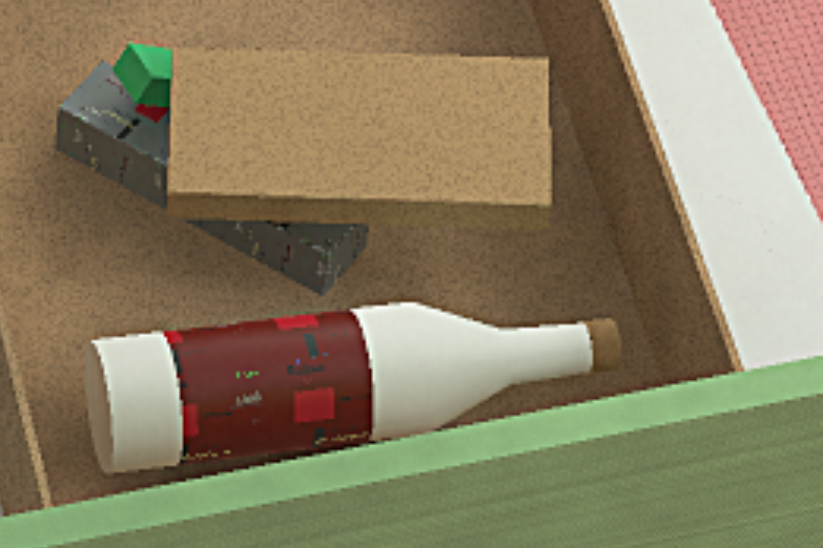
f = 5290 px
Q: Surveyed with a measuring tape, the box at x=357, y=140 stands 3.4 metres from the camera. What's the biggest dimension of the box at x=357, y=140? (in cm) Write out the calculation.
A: Distance from the camera = 340.0 cm (your figure)
Endpoints: (172, 132), (547, 144)
Apparent span = sqrt((547 - 172)^2 + (144 - 132)^2) = 375 px
Physical span = distance from the camera * apparent span / focal length = 340.0 * 375 / 5290 = 24.1 cm
